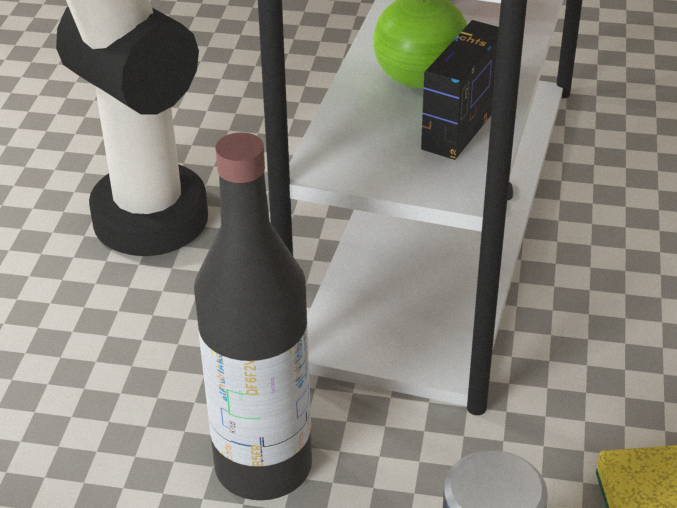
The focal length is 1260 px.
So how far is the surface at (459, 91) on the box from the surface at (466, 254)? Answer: 10.6 inches
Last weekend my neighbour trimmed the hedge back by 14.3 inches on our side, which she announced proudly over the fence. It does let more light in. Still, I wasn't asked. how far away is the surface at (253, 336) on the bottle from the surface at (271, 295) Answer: 1.3 inches
